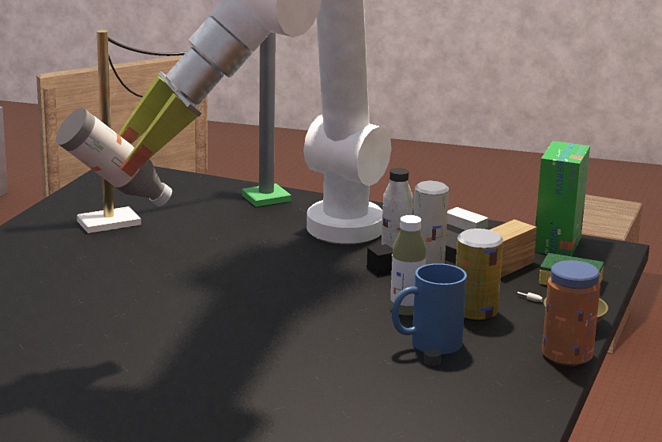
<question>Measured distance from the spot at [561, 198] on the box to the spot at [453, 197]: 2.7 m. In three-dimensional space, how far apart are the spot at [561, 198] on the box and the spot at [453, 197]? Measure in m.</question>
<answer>2.7 m.</answer>
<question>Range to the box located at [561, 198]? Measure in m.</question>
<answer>2.3 m.</answer>
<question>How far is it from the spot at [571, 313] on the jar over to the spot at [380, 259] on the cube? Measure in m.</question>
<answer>0.4 m.</answer>
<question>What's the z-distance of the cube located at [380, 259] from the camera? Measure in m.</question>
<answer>2.2 m.</answer>
